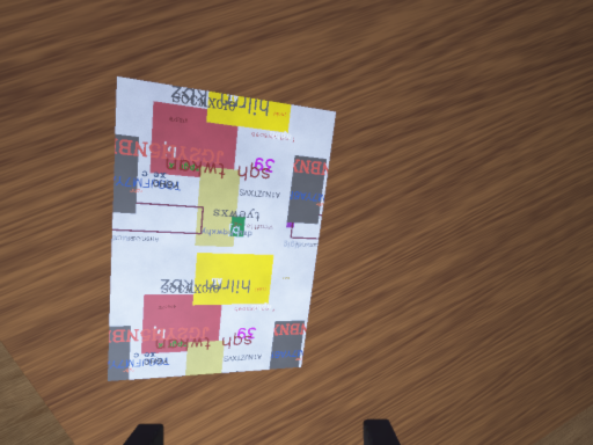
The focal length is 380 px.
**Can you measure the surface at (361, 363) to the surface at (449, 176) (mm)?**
257 mm.

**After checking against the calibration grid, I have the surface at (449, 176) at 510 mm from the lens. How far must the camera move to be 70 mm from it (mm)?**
440 mm.

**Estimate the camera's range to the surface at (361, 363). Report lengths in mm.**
533 mm.

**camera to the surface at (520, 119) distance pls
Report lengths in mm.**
525 mm.

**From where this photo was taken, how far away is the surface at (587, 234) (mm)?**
616 mm.

